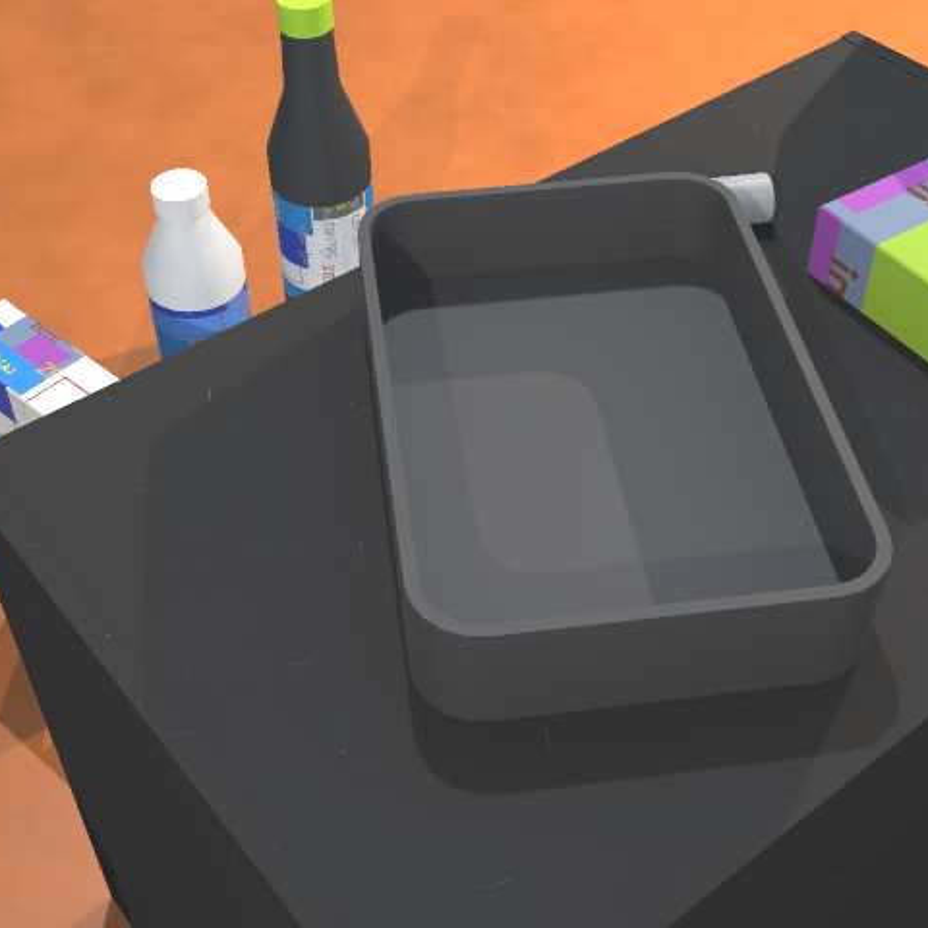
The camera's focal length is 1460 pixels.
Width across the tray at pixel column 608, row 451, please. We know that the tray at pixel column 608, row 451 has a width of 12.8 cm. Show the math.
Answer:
Physical size ≈ 12.8 cm (given)
No estimate is needed, so the answer is 12.8 cm.
